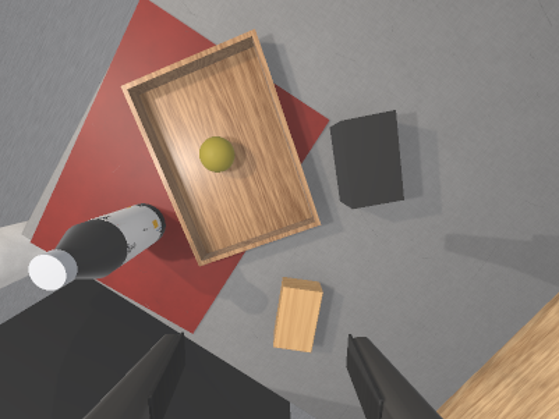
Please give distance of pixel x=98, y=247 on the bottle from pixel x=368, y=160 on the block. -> 281 millimeters
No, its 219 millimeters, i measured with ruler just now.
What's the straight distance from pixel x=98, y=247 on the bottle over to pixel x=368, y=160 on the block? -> 219 millimeters
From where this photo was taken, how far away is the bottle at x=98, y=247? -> 193 millimeters
